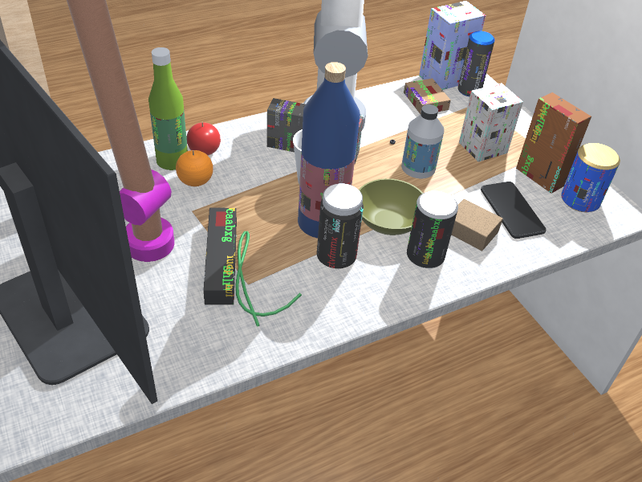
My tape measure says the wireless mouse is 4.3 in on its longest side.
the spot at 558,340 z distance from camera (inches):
75.5
